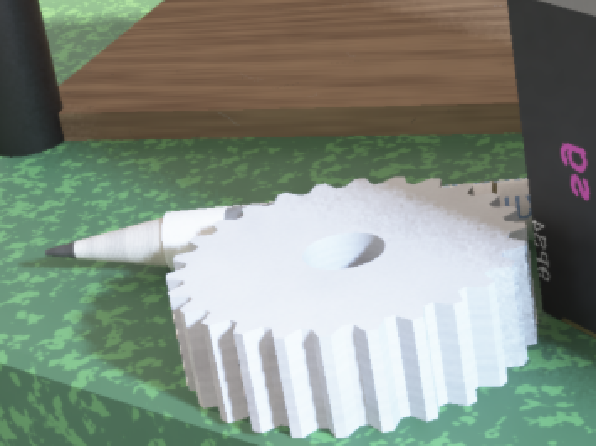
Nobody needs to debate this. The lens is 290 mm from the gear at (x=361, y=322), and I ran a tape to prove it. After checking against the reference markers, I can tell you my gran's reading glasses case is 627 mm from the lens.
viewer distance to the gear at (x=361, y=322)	290 mm.
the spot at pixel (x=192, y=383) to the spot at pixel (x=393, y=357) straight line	42 mm.
